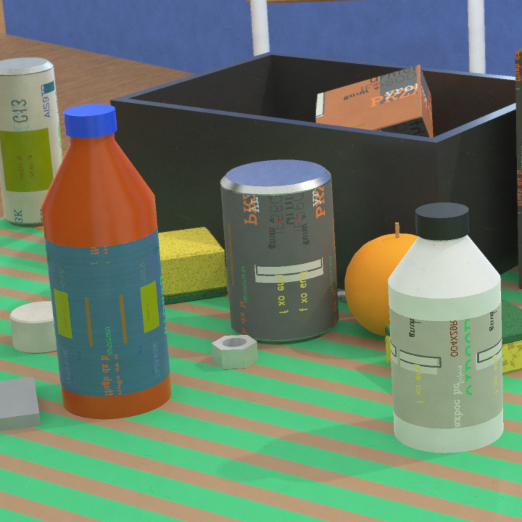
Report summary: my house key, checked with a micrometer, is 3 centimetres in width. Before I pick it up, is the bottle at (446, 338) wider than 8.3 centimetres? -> No
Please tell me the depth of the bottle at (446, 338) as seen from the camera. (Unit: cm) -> 93.3 centimetres
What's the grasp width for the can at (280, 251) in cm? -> 7.2 centimetres
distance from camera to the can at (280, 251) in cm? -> 110 centimetres
